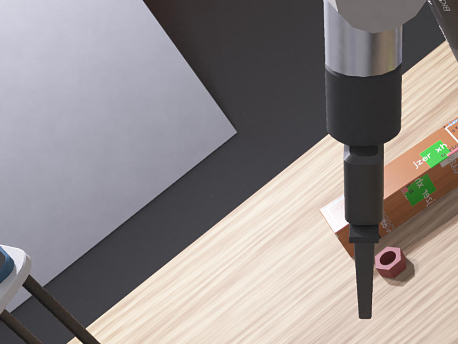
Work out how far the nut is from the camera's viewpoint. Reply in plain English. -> Roughly 1.018m.
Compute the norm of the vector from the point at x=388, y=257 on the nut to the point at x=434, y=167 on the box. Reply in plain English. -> Around 0.096m.
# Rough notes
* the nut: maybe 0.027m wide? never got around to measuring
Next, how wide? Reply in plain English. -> About 0.028m across.
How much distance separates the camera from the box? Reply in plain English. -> Estimated at 1.022m.
